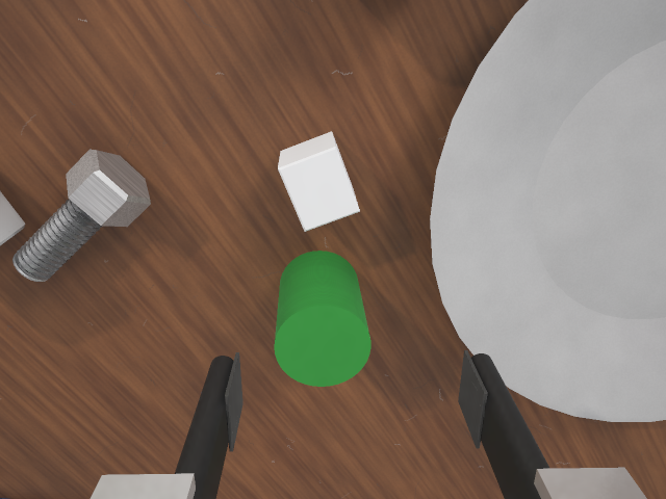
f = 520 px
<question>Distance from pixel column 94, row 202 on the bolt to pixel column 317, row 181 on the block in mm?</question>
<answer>80 mm</answer>
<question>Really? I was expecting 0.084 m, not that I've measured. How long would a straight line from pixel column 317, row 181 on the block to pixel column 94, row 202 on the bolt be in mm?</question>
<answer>80 mm</answer>
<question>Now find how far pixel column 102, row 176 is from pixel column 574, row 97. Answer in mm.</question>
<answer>178 mm</answer>
